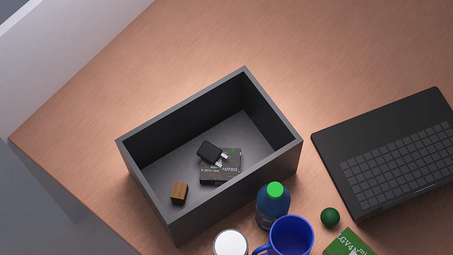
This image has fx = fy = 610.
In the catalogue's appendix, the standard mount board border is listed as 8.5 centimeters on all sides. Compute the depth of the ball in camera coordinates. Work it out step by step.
Actual size ≈ 3.9 cm
Opposite edges: (320, 217), (339, 217)
Size in pixels = 339 - 320 = 19 px
Depth = focal length · actual size / size in pixels = 610 · 3.9 / 19 = 125.2 cm
